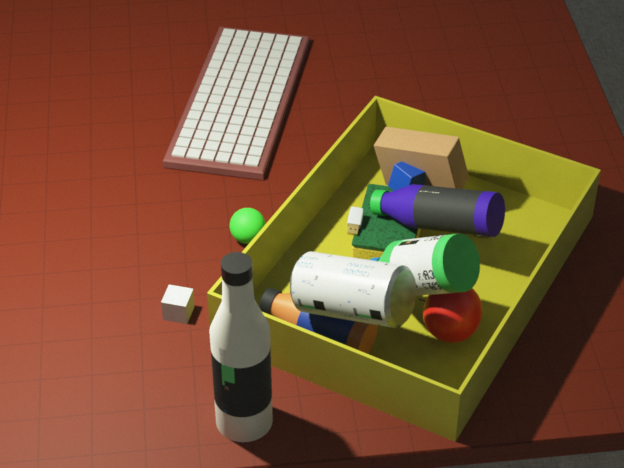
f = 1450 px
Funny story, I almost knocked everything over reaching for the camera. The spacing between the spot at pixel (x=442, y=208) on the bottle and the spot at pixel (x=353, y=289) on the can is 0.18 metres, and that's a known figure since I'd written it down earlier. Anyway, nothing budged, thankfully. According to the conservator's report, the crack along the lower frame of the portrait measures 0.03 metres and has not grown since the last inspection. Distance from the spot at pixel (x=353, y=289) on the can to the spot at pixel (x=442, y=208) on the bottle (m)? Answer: 0.18
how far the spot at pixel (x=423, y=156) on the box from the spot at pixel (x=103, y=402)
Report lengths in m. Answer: 0.44
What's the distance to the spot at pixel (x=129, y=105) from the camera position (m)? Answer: 1.79
